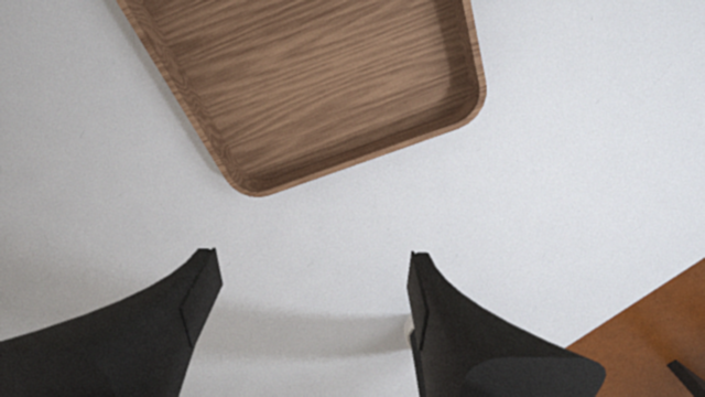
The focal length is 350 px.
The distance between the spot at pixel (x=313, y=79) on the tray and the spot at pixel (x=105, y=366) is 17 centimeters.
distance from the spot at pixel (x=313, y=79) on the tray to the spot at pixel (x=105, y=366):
17 centimeters
